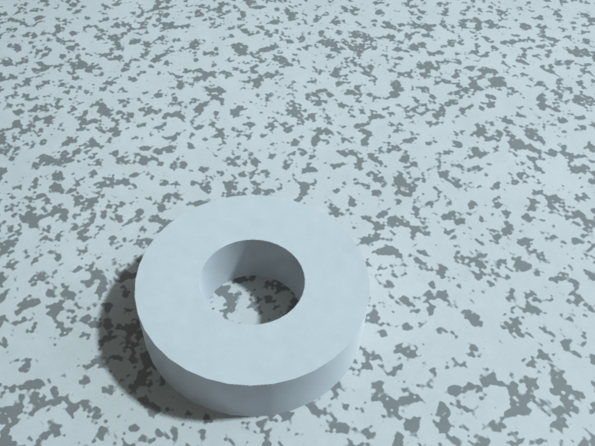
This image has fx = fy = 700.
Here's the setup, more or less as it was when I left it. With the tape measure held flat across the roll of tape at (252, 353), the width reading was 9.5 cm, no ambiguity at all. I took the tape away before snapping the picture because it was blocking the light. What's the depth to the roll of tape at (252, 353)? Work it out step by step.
Physical span ≈ 9.5 cm (your figure)
Edges: (136, 305), (367, 305)
Span in pixels = 367 − 136 = 231 px
Depth = focal length × physical span / span in pixels = 700 × 9.5 / 231 = 28.8 cm
